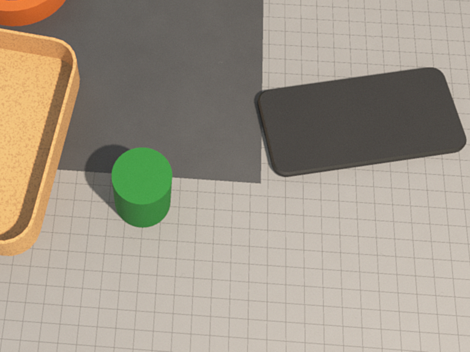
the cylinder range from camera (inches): 22.3
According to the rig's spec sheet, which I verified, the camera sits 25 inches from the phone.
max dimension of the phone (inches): 6.1
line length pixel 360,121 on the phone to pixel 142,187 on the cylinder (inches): 7.5
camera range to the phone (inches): 25
